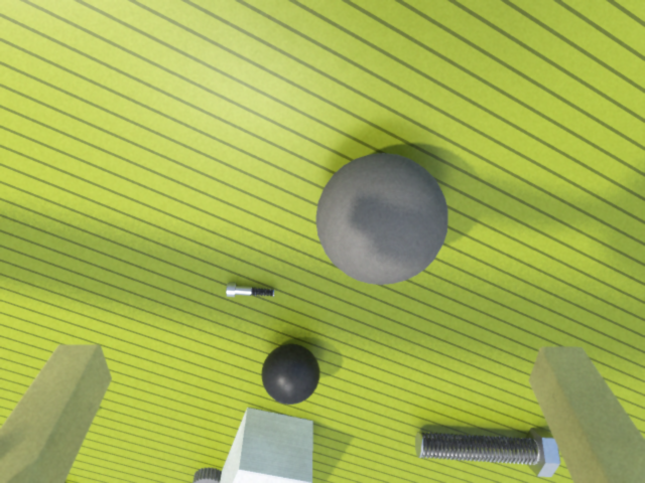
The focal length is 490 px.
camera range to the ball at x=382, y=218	21.9 cm.
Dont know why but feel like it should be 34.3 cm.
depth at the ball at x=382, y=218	21.9 cm.
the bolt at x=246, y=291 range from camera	31.1 cm.
